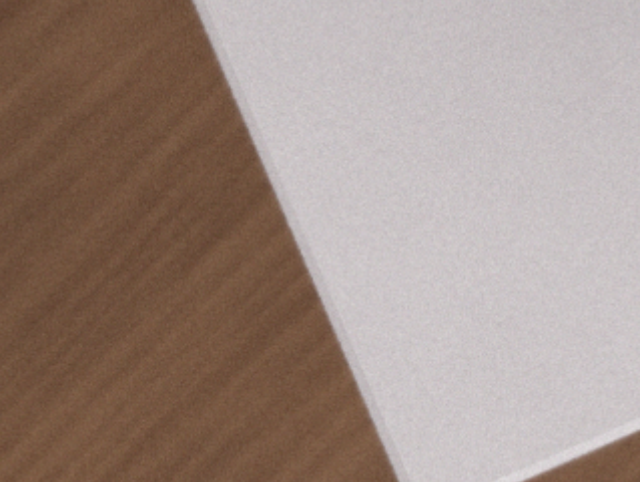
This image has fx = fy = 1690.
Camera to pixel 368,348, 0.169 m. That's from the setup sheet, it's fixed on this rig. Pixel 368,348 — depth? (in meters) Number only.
0.169
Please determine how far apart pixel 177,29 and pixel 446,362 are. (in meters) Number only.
0.276
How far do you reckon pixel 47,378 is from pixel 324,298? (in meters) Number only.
0.257
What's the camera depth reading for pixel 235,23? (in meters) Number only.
0.176
